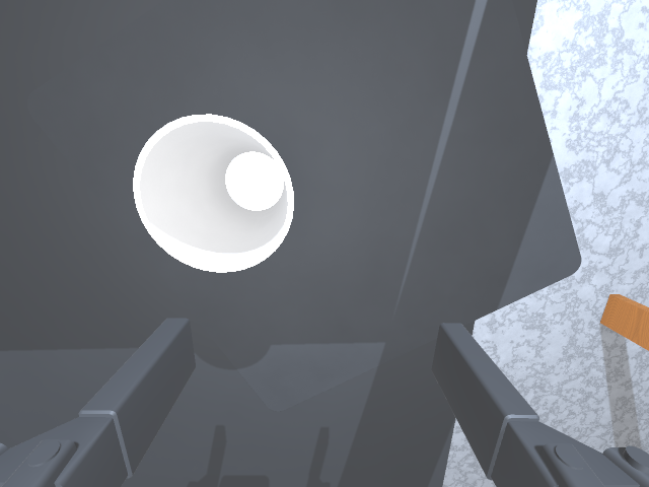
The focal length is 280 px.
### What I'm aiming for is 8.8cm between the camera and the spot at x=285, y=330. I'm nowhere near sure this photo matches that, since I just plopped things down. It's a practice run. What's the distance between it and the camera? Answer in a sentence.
The camera is 27.1cm from the spot at x=285, y=330.

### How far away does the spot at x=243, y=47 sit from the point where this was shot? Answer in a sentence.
The depth is 19.9cm.

